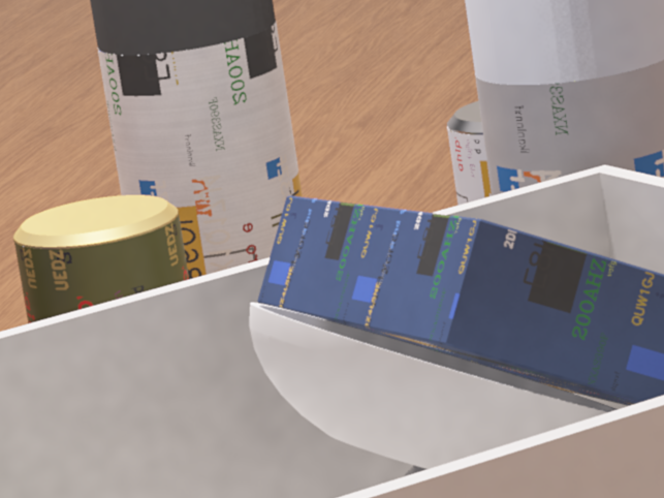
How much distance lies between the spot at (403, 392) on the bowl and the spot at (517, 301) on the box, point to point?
0.049 m.

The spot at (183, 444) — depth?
1.381 m.

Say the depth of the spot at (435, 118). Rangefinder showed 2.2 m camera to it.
2.2 m.

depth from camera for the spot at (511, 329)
1.177 m.

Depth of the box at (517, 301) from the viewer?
1.177 m.

